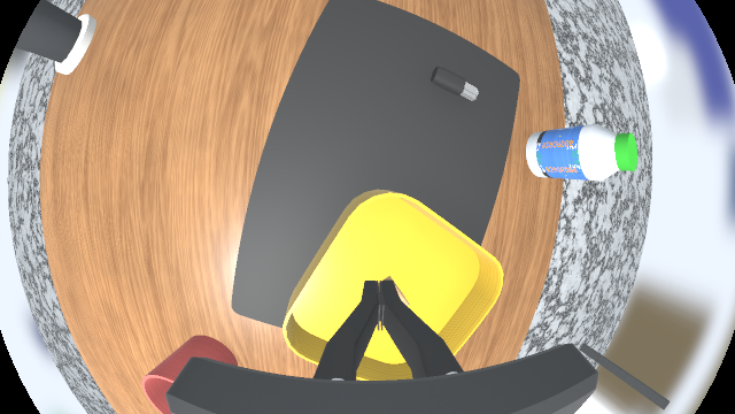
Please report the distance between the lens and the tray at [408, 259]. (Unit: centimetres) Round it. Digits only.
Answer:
20
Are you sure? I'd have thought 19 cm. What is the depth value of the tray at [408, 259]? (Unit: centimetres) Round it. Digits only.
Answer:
20
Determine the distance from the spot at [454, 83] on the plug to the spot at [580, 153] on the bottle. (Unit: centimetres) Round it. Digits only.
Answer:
12
